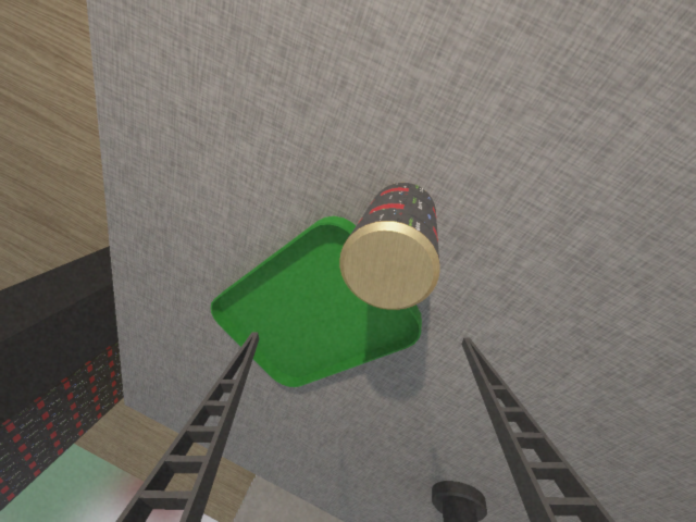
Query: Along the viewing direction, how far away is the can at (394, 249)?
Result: 0.169 meters
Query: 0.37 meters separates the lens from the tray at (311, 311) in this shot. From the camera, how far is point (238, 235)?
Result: 0.346 meters
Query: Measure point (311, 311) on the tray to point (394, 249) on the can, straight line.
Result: 0.229 meters
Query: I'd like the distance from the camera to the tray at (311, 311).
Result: 0.37 meters
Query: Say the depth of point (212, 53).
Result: 0.257 meters
